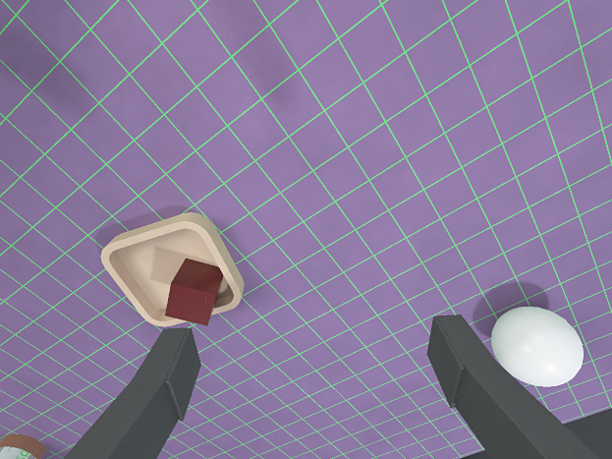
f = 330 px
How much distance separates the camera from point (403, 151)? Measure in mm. about 243 millimetres
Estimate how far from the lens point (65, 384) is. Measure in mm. about 369 millimetres
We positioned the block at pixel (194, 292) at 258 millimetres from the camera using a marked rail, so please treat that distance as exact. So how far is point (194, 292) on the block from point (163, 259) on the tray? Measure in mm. about 52 millimetres
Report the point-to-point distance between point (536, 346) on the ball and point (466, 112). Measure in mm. about 195 millimetres
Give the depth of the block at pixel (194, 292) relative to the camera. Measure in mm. 258 millimetres
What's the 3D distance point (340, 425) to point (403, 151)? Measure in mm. about 342 millimetres
